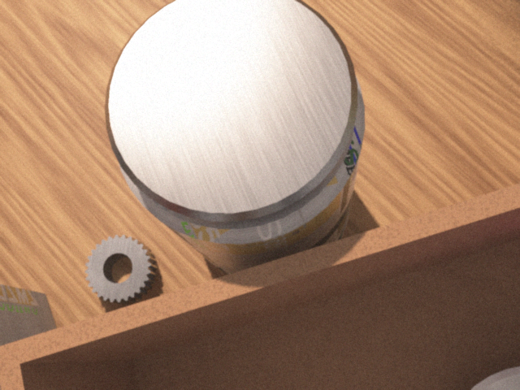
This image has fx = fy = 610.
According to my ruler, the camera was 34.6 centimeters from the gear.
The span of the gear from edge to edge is 3.8 centimeters.
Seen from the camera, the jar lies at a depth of 20 centimeters.
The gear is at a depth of 34.6 centimeters.
